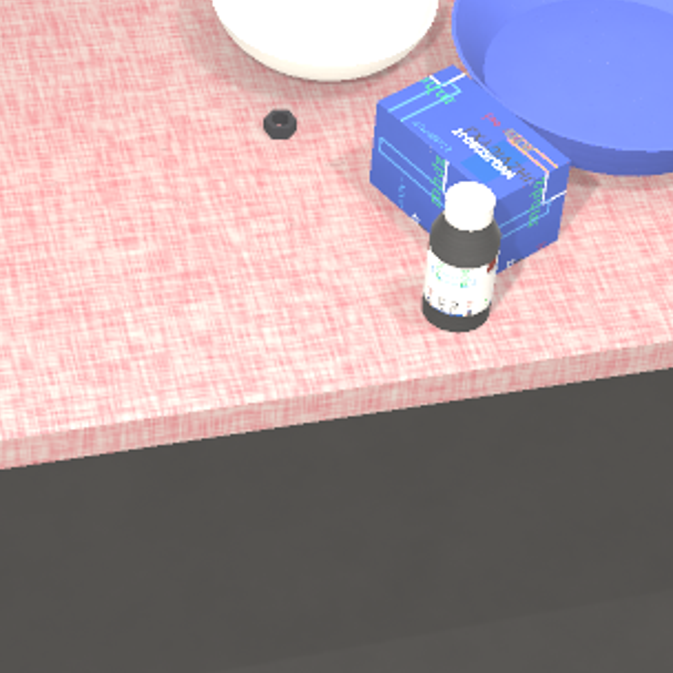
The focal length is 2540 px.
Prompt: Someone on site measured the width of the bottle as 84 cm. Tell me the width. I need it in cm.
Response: About 4 cm, going by the photo. Is 84 cm a typo?

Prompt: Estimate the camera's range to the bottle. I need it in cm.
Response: 156 cm

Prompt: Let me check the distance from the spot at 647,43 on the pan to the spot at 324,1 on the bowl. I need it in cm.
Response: 23 cm

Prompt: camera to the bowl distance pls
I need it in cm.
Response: 182 cm

